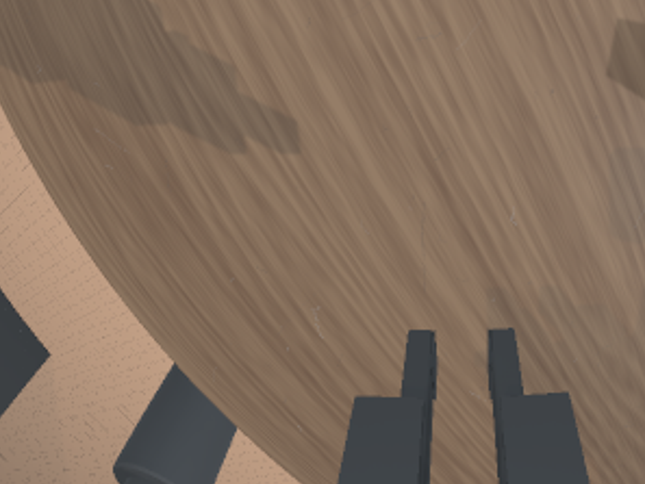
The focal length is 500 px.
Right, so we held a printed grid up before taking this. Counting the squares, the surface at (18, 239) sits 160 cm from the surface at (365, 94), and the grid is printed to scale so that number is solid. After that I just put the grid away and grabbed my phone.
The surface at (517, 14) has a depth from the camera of 16.7 cm.
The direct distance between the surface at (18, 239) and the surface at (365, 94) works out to 160 cm.
